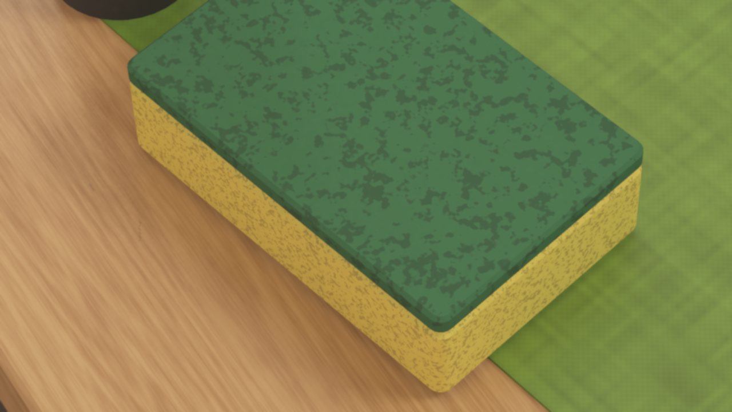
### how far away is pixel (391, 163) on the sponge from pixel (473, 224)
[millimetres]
~25 mm

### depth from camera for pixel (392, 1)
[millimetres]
~666 mm

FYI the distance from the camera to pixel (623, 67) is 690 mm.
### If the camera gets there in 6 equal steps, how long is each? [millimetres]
115 mm

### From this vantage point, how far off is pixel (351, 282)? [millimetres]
~630 mm

